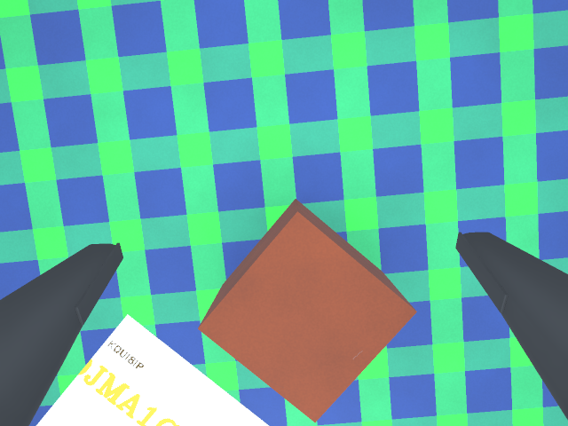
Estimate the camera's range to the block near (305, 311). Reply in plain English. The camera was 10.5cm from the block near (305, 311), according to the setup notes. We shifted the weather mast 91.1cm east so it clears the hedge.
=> The camera is 10.5cm from the block near (305, 311).
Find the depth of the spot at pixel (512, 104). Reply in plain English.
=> That's 13.7cm.
